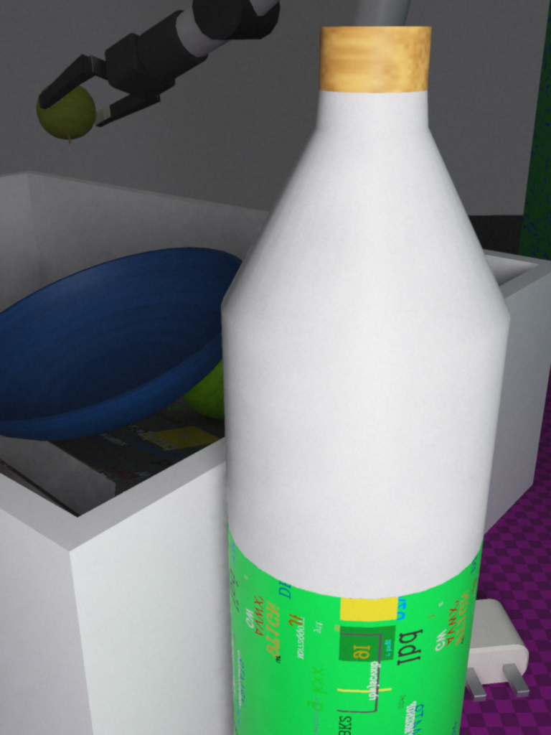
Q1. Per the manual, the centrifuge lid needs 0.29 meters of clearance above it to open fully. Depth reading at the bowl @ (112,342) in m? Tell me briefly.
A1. The camera is 0.507 meters from the bowl @ (112,342).

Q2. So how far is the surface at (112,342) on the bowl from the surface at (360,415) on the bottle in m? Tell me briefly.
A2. Close to 0.327 meters.

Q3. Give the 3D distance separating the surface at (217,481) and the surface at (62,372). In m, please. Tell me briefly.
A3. They're about 0.243 meters apart.

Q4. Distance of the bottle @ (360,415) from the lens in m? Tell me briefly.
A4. 0.208 meters or so.

